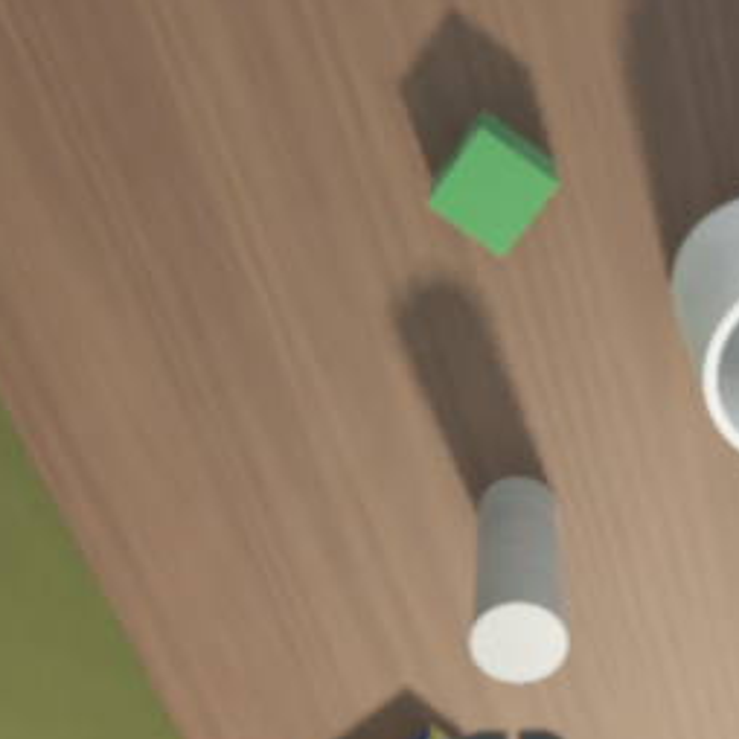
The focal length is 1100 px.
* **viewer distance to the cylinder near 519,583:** 36.7 cm
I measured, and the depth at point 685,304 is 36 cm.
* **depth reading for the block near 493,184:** 35.5 cm
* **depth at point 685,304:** 36 cm
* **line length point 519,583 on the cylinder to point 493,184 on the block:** 13.2 cm
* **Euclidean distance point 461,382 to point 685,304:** 9.5 cm
